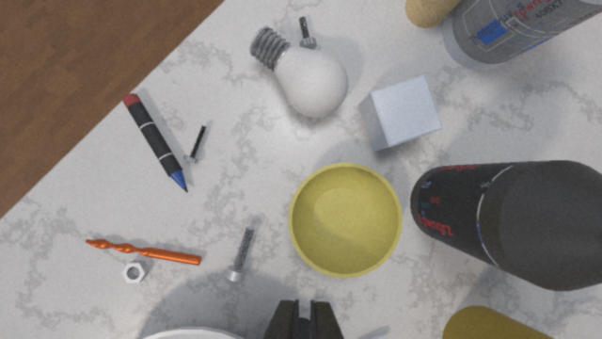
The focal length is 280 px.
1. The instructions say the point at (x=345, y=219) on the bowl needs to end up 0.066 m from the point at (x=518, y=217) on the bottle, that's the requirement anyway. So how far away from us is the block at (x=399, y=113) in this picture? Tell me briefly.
That's 0.2 m.
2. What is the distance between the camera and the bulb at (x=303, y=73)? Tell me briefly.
Somewhere near 0.194 m.
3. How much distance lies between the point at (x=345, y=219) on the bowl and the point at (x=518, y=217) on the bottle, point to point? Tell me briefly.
~0.125 m
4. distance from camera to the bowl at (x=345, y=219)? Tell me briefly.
Somewhere near 0.236 m.
